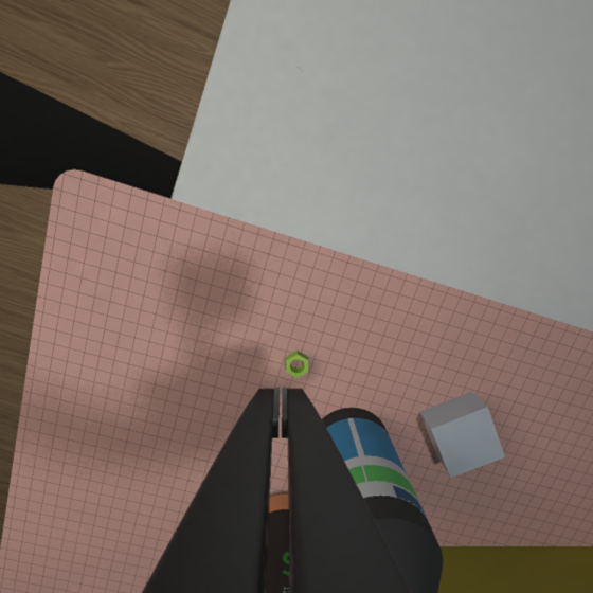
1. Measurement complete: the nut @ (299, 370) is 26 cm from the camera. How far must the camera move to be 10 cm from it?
It works out to 16 cm.
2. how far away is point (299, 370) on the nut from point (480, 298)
The segment joining point (299, 370) on the nut and point (480, 298) has a length of 14.4 cm.
